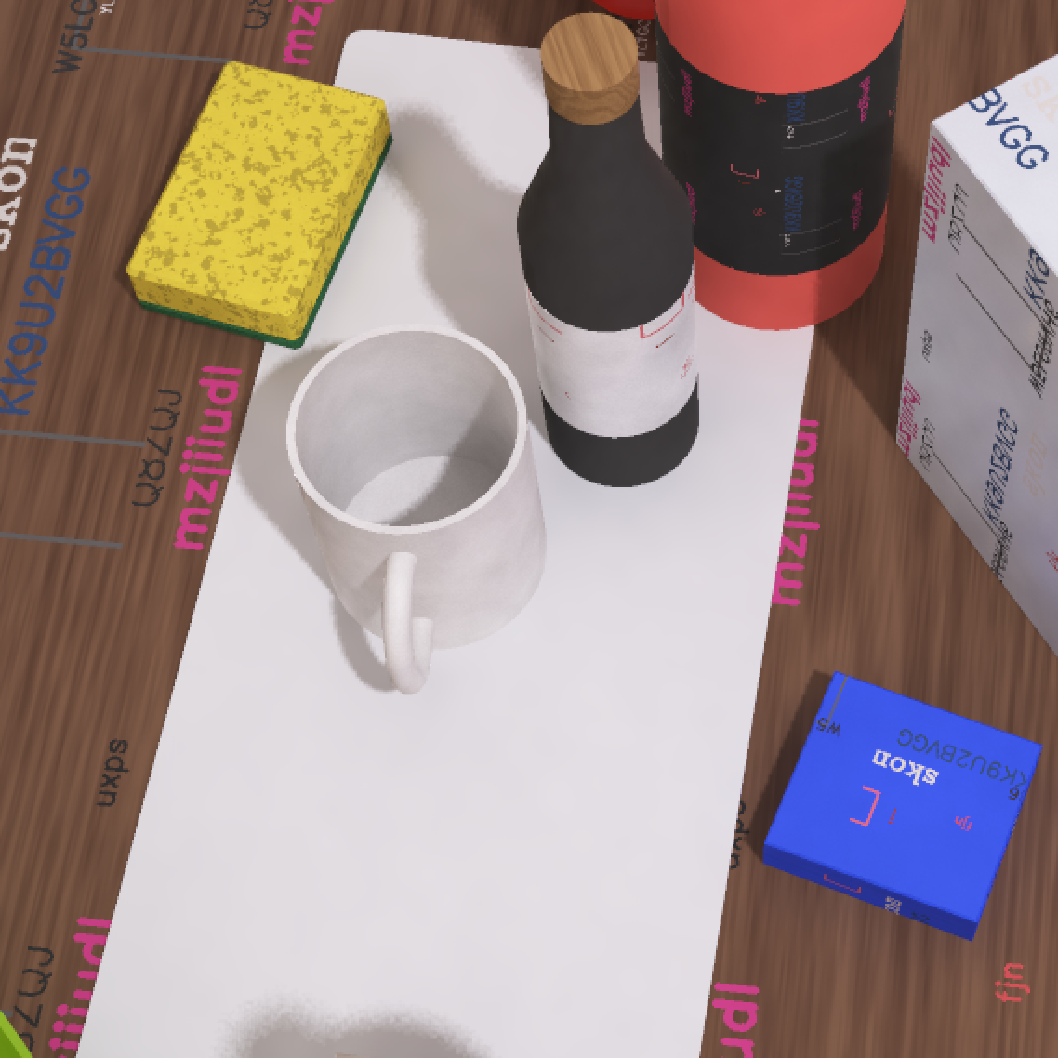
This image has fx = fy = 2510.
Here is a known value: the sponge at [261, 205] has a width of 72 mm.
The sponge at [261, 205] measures 72 mm across.
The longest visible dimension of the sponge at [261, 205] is 107 mm.
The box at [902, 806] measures 76 mm across.
